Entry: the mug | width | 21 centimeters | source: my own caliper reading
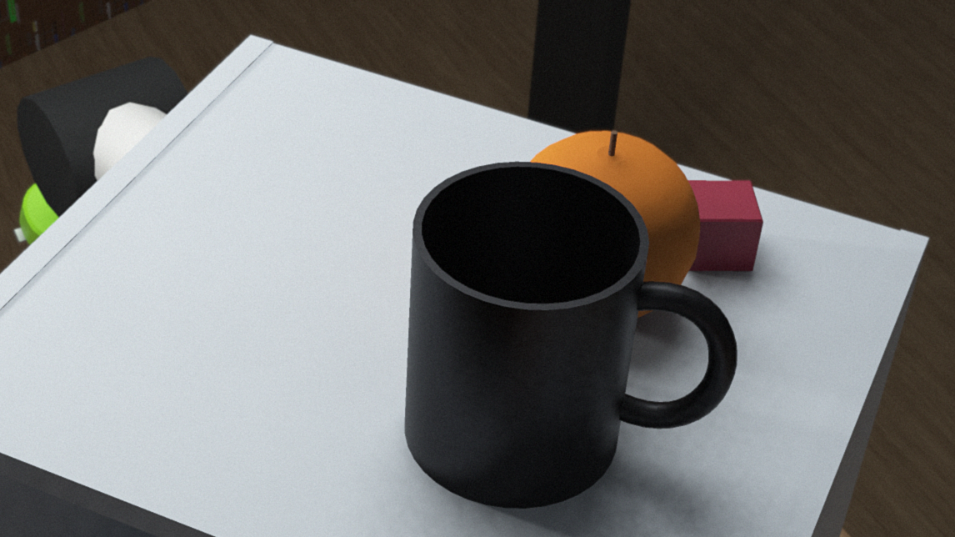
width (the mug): 21 centimeters.
